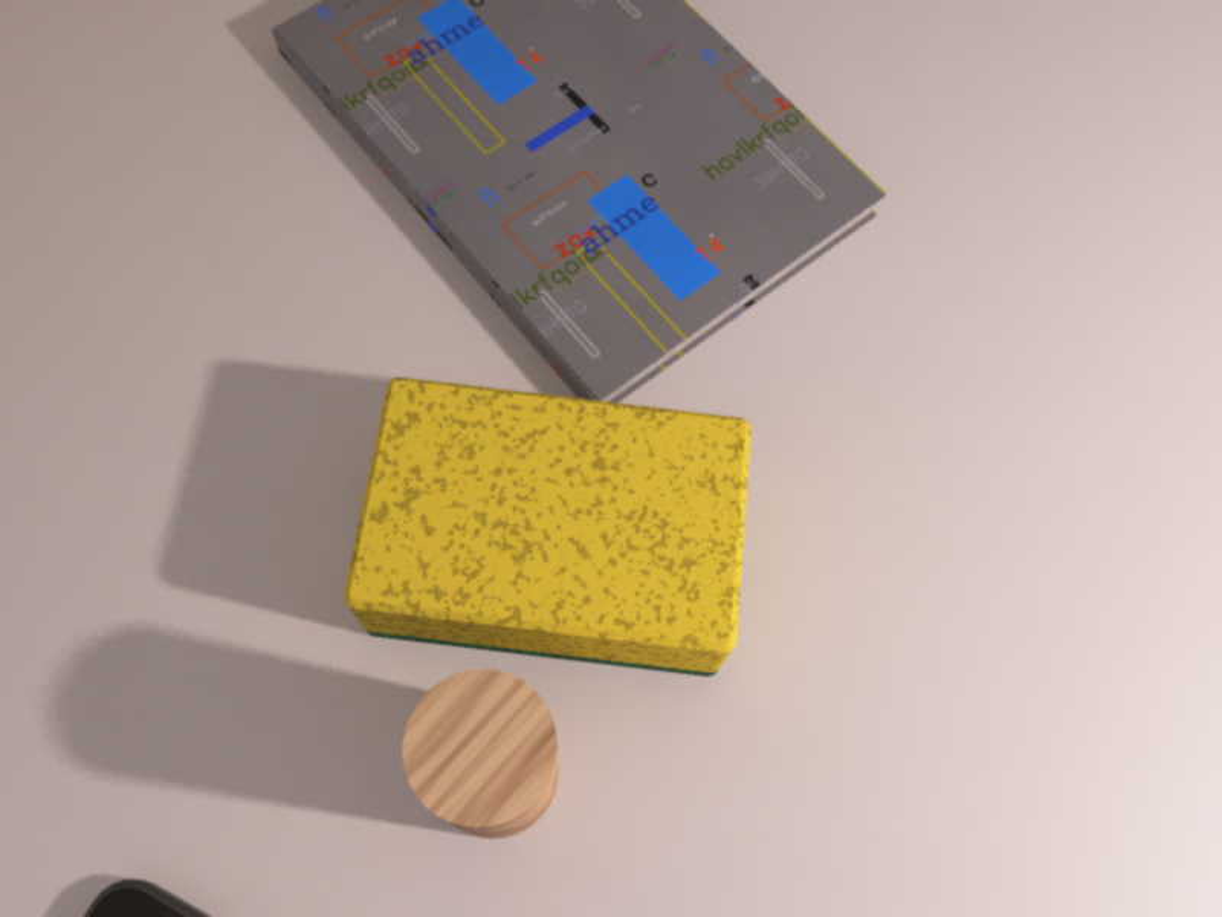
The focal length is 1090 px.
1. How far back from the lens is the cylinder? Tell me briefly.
26 centimeters from the camera.
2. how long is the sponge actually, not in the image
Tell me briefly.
About 11 centimeters, I think.
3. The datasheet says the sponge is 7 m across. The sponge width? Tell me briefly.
About 7 centimeters, going by the photo. Is 7 m a typo?
